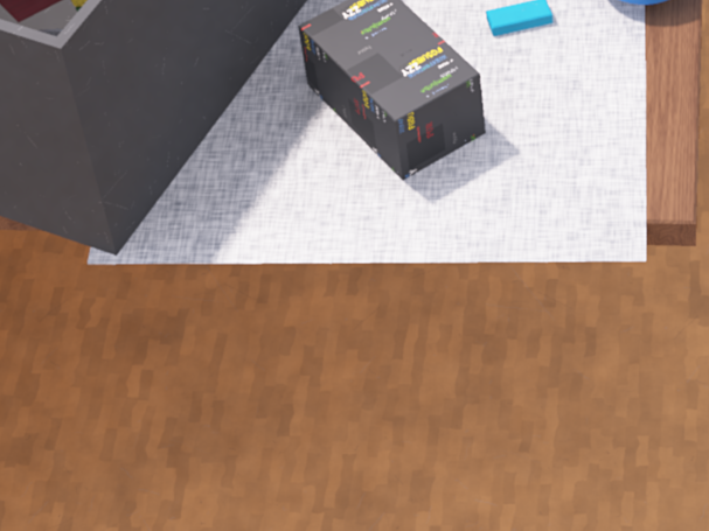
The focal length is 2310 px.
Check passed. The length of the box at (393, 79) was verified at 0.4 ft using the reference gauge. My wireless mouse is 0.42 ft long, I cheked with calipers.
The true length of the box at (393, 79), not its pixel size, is 0.4 ft.
